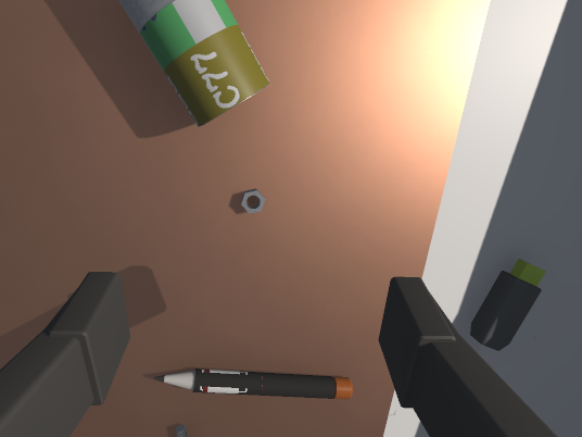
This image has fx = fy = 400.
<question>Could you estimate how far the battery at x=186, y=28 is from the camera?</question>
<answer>The camera is 5.2in from the battery at x=186, y=28.</answer>
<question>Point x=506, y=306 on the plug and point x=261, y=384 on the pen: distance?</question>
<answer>Somewhere around 5.1in.</answer>
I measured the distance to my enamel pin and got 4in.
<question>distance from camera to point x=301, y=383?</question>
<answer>Depth: 8in.</answer>
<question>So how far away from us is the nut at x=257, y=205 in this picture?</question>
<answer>The depth is 7.1in.</answer>
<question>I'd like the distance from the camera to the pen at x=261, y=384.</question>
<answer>7.8in.</answer>
